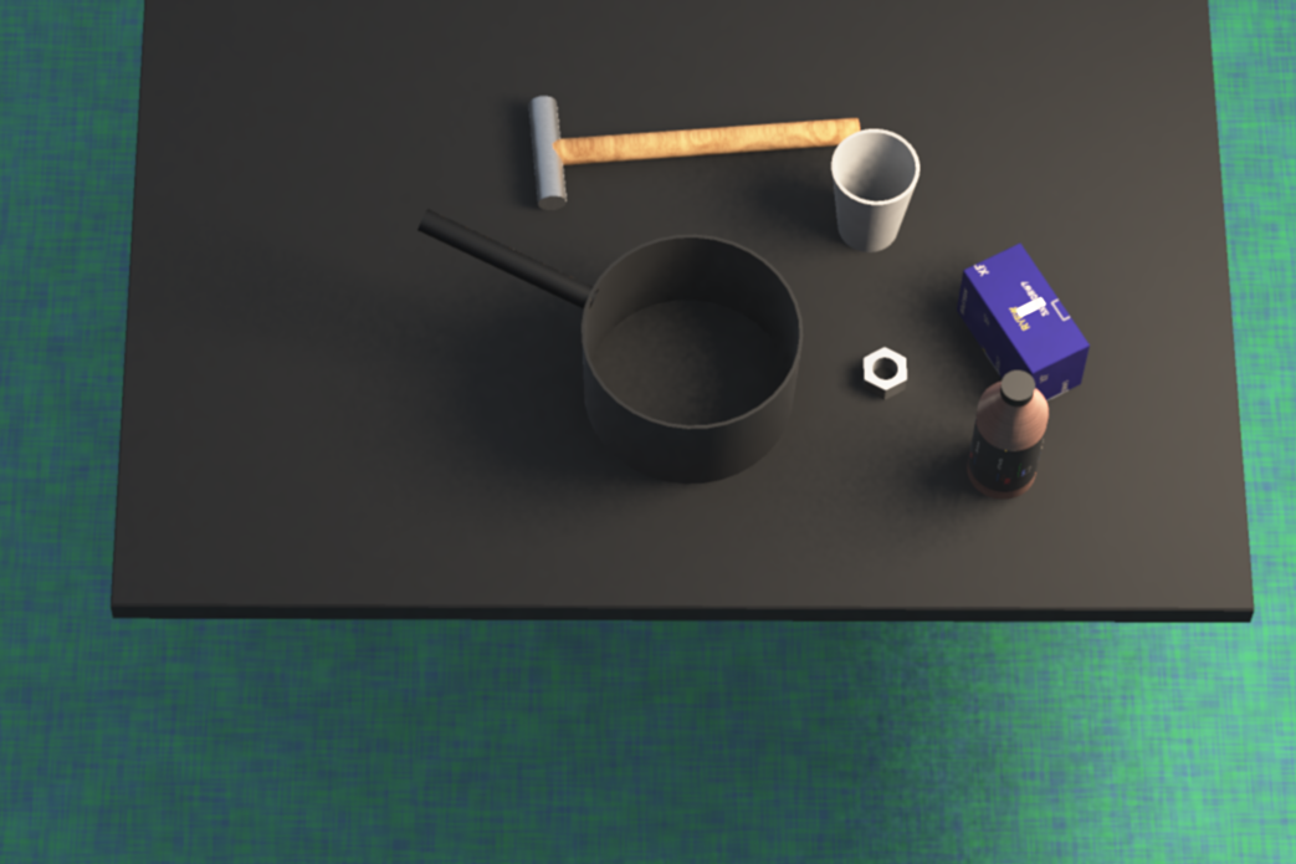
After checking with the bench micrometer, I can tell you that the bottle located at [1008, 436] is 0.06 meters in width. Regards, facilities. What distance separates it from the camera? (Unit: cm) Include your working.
Physical size = 6.0 cm (as stated)
Endpoints: (975, 427), (1042, 441)
Size in pixels = √((1042 − 975)² + (441 − 427)²) = 68 px
Focal length ≈ 4390 px
Distance from the camera = focal length × physical size ÷ size in pixels = 4390 × 6.0 ÷ 68 = 387.4 cm
